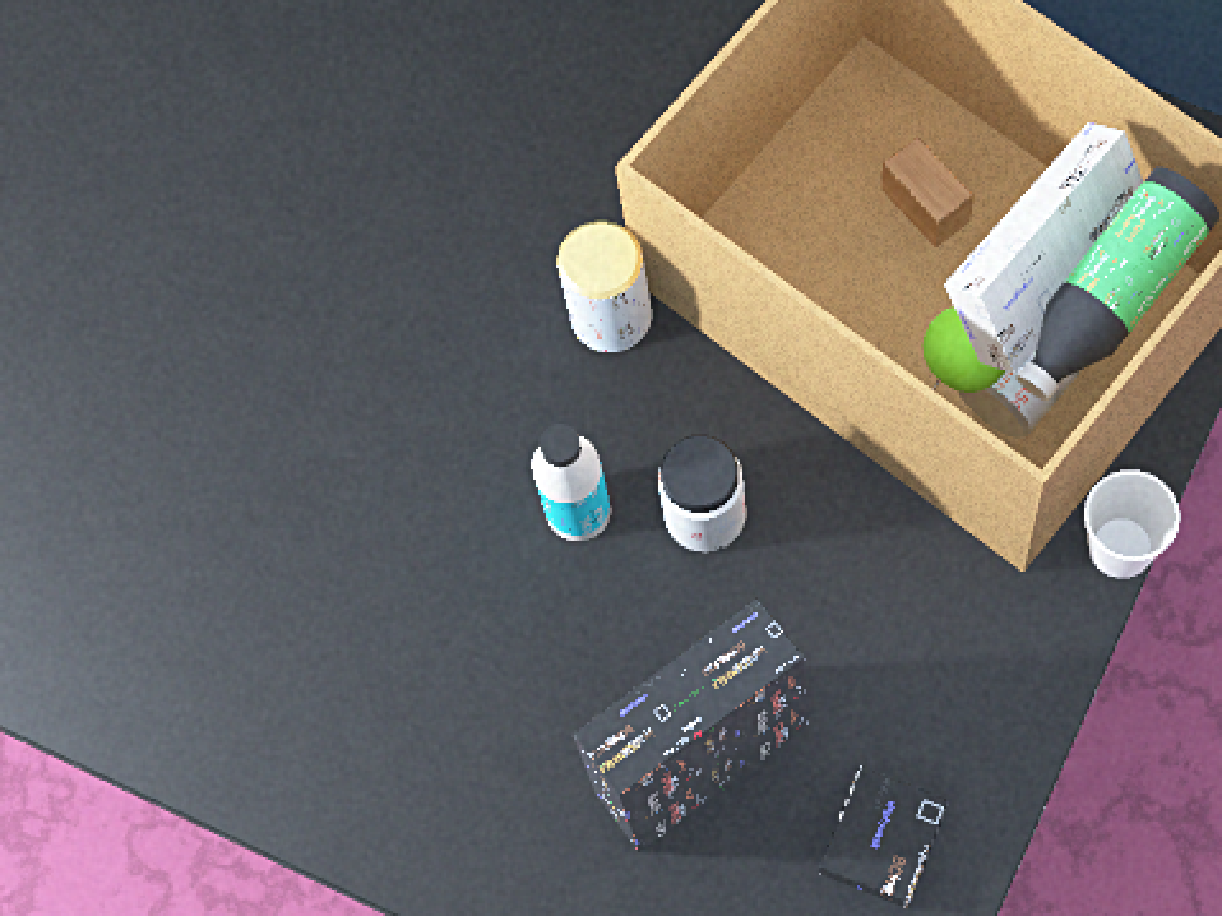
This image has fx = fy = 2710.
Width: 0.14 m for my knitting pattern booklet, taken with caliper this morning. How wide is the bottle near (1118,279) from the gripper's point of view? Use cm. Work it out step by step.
Depth ≈ 201.7 cm
Opposite edges: (1079, 262), (1143, 313)
Apparent size = √((1143 - 1079)² + (313 - 262)²) = 82 px
True size = depth × apparent size / focal length = 201.7 × 82 / 2710 = 6.1 cm
